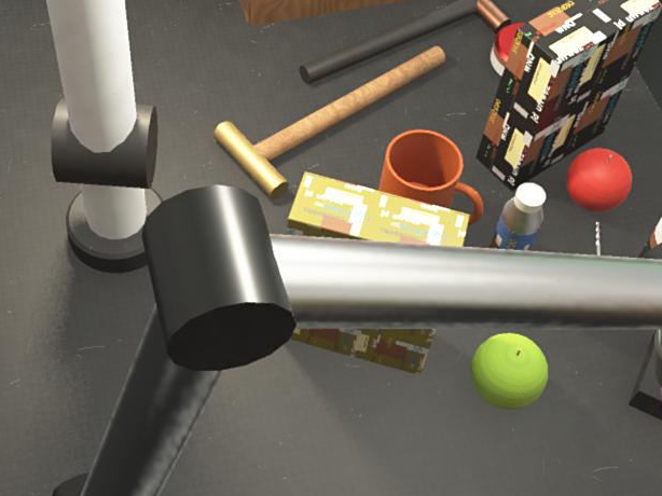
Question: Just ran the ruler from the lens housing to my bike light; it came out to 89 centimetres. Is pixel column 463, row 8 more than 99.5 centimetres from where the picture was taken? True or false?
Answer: True.

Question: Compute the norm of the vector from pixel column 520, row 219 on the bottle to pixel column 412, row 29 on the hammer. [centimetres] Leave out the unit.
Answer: 35.7

